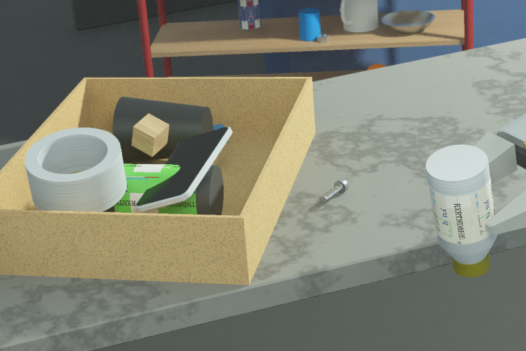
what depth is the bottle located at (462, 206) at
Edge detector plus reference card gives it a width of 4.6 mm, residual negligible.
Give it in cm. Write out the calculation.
4.6 mm can't be right, so I'll go by the picture.
True span ≈ 4.6 cm
Edges: (434, 215), (494, 206)
Apparent span = sqrt((494 - 434)^2 + (215 - 206)^2) = 61 px
Focal length ≈ 1360 px
Distance = focal length * true span / apparent span = 1360 * 4.6 / 61 = 102.6 cm
